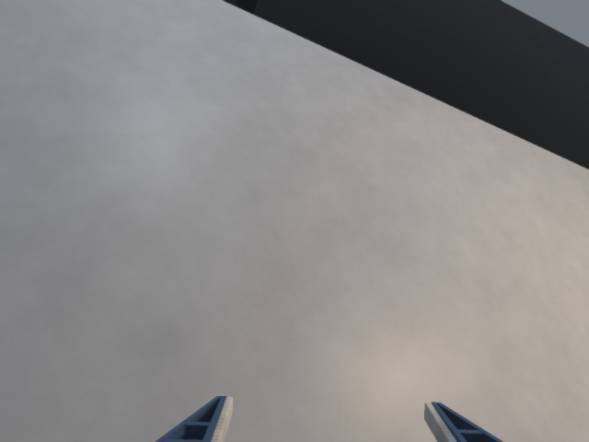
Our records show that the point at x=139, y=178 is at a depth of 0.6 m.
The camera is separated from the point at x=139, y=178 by 0.6 m.
